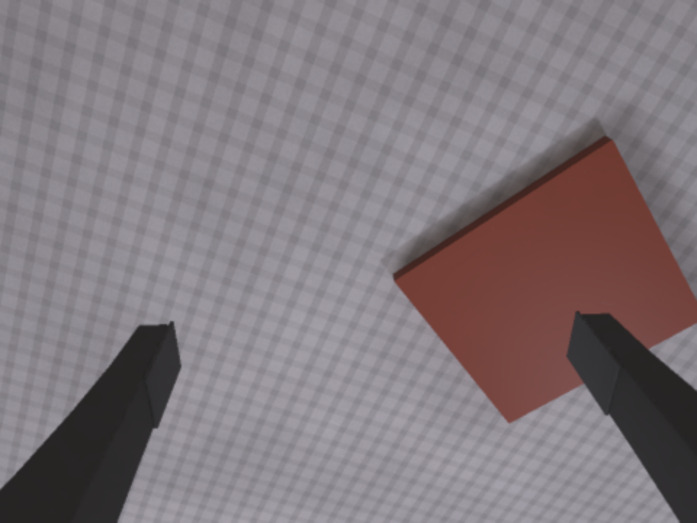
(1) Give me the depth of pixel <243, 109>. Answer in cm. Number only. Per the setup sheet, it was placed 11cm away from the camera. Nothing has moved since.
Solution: 11
